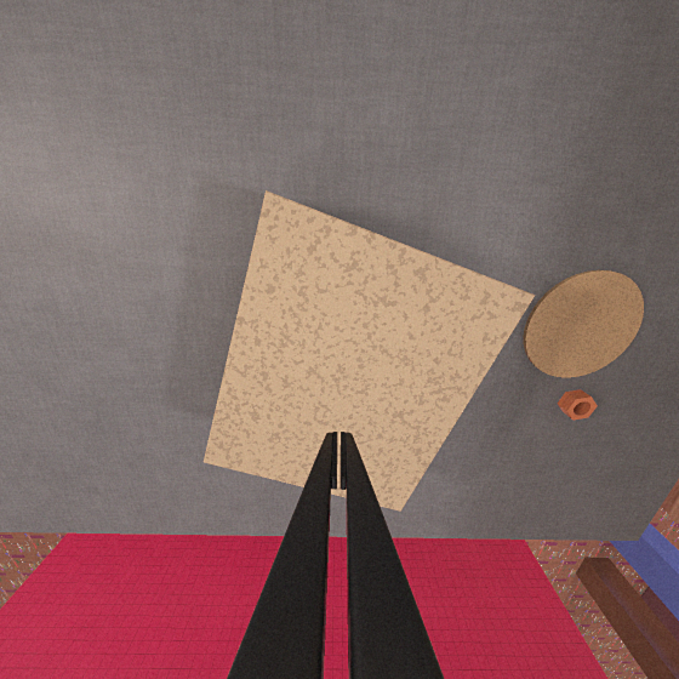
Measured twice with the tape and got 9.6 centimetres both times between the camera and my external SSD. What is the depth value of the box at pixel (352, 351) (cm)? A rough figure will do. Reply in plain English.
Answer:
Close to 20 centimetres.
